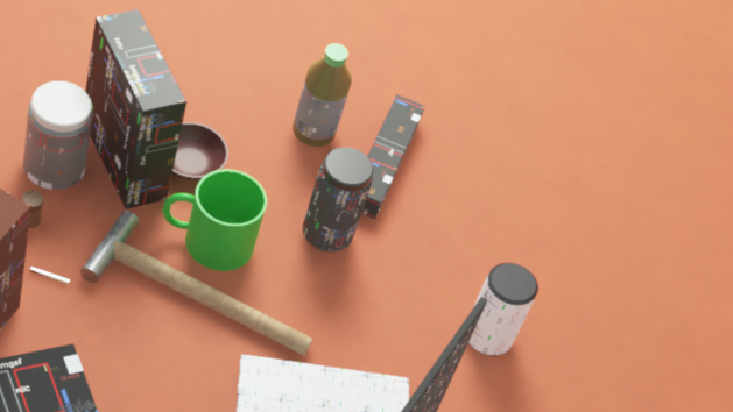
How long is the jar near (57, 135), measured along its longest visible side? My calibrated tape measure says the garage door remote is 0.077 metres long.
I make the jar near (57, 135) about 0.14 metres.
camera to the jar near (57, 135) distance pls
Roughly 2.4 metres from the viewpoint.
